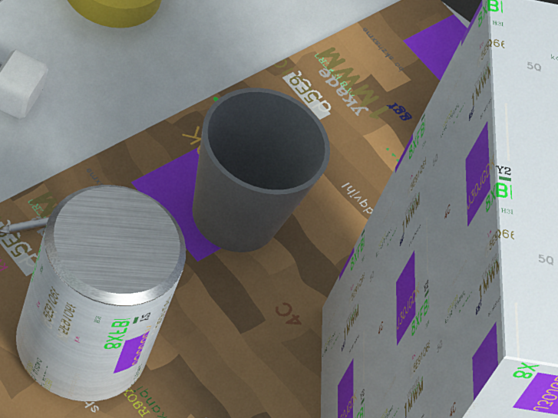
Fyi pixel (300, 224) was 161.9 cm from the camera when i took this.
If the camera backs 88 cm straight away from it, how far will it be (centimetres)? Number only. 249.9
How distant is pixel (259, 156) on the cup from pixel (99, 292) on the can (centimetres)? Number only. 28.7
